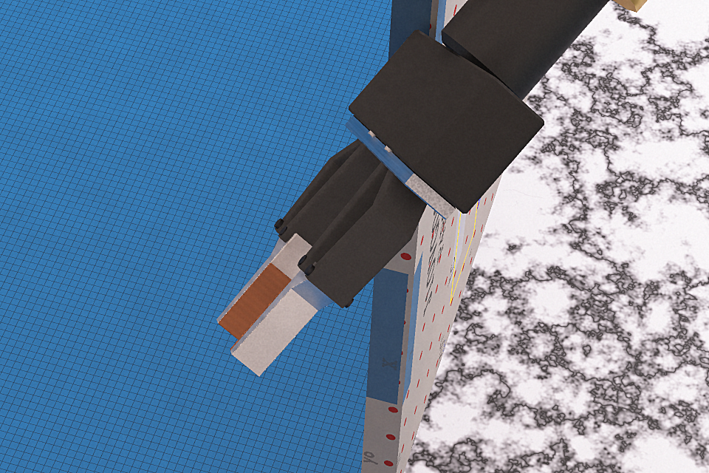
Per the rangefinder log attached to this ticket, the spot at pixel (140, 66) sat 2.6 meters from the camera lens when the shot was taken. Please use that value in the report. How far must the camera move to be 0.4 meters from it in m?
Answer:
2.2 meters.
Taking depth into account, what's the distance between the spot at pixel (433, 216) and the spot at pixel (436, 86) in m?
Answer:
0.241 meters.
